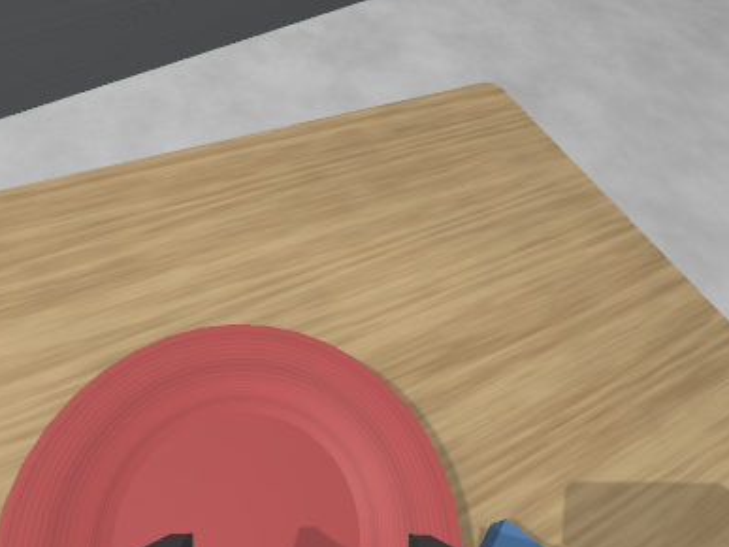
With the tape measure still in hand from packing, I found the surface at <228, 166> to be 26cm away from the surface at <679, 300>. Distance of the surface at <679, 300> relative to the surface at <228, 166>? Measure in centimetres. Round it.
26cm
